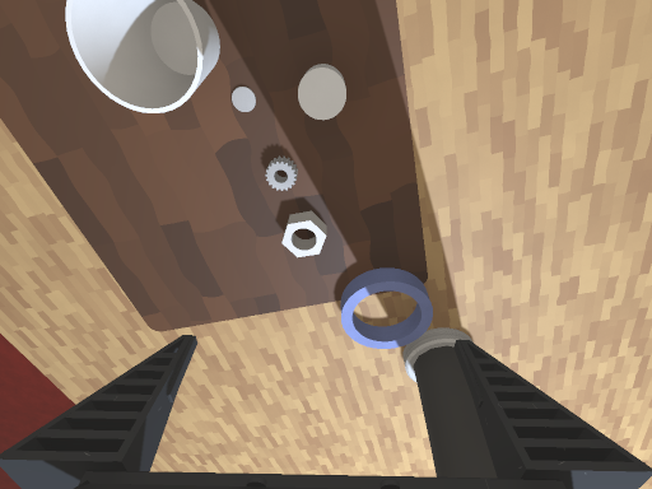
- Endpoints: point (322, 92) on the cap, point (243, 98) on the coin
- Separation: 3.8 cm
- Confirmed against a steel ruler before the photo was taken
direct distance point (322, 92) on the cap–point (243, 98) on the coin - 3.8 cm
